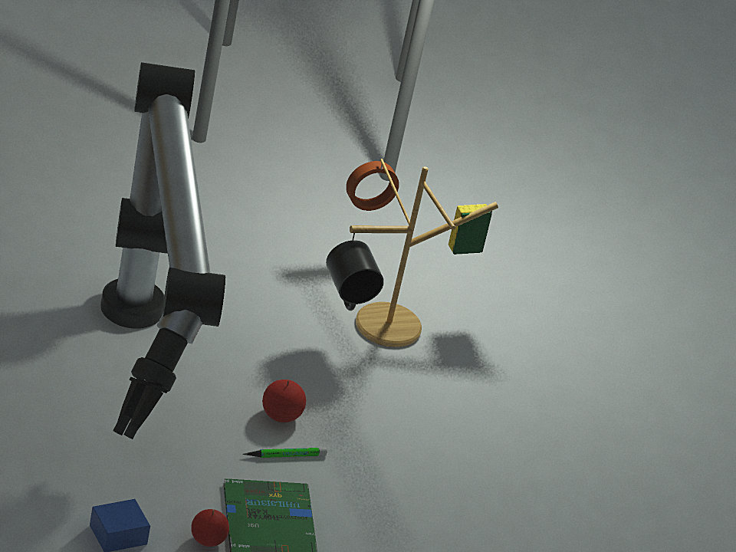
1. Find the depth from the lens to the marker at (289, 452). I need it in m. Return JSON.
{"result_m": 4.28}
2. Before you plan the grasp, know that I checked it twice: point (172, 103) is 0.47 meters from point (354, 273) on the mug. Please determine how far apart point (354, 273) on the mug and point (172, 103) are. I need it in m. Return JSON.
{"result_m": 0.47}
